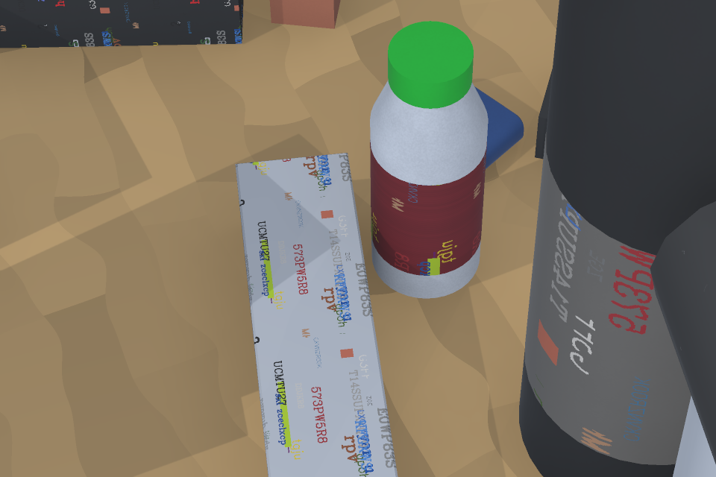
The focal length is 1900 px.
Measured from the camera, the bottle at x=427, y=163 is 0.68 m away.
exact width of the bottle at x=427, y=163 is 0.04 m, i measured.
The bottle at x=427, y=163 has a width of 0.04 m.
